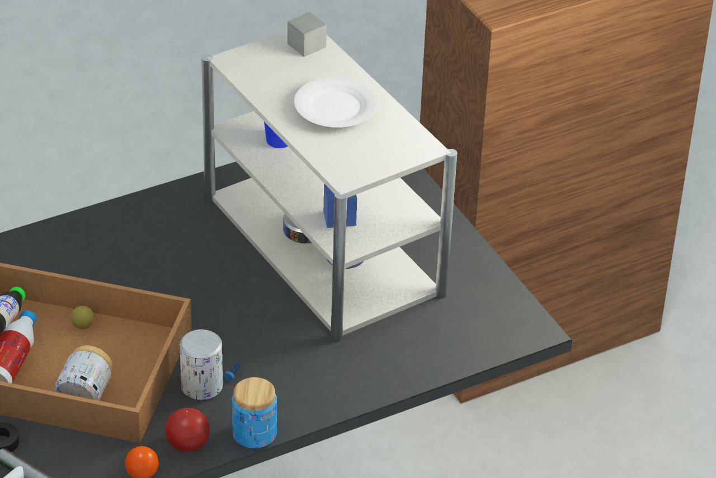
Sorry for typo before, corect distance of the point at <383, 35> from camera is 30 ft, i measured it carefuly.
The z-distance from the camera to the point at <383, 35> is 30 ft.
